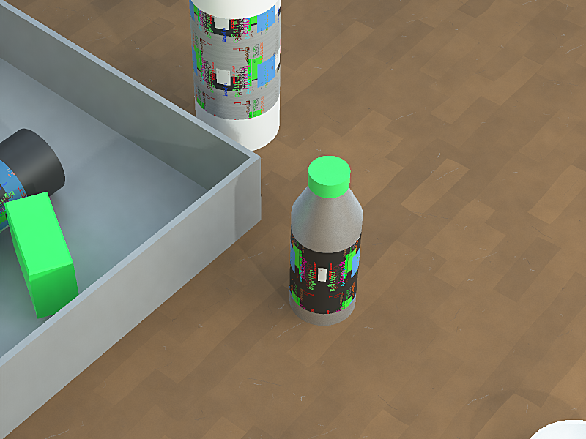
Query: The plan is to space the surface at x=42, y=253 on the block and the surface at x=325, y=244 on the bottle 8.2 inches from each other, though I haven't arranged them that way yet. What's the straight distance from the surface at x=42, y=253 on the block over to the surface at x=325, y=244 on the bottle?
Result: 8.6 inches
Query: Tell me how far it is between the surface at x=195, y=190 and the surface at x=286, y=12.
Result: 10.4 inches
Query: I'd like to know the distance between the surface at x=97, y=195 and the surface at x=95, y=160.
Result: 1.7 inches
